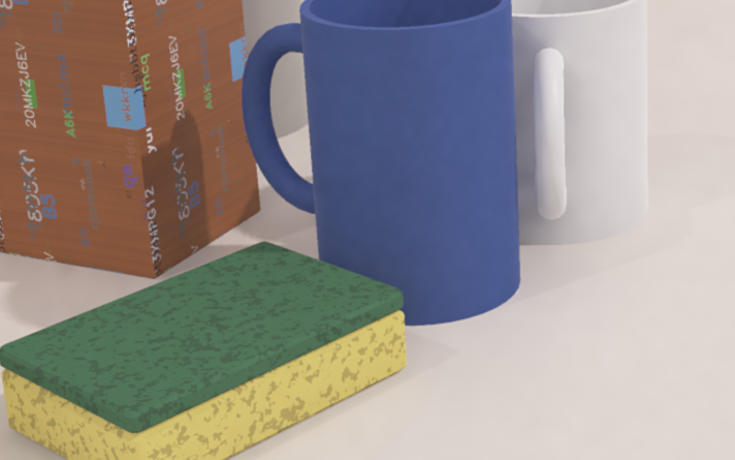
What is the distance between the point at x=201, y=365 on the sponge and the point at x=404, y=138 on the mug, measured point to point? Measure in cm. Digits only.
10
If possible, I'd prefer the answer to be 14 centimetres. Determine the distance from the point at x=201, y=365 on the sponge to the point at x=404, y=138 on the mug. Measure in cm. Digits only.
10
